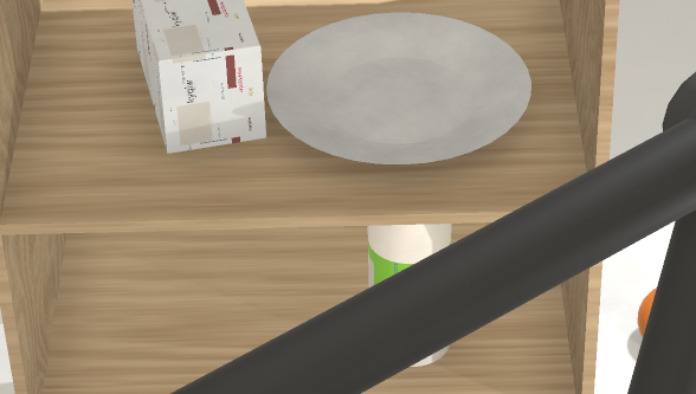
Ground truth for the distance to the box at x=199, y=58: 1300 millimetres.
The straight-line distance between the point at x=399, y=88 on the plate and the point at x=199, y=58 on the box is 150 millimetres.
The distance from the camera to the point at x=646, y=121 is 3238 millimetres.
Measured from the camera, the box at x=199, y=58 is 1300 millimetres away.
